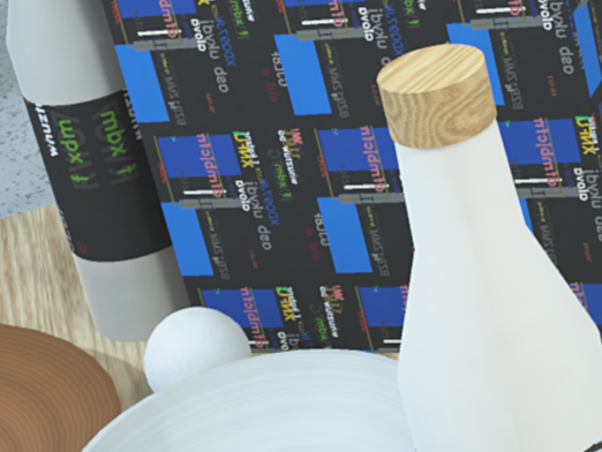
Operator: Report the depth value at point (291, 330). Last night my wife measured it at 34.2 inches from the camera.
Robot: Depth: 34.2 inches.
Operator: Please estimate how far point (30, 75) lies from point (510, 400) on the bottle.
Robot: I get 12.8 inches.
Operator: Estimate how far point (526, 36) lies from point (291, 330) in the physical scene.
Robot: Straight line: 5.9 inches.
